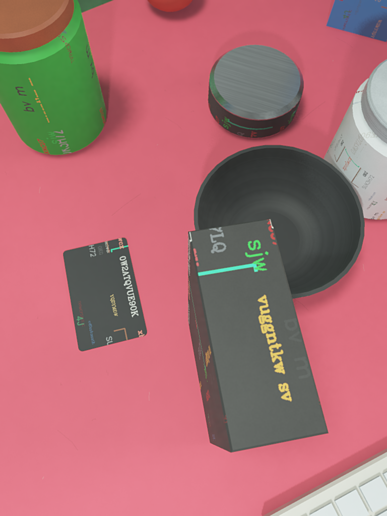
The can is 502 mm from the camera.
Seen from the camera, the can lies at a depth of 502 mm.
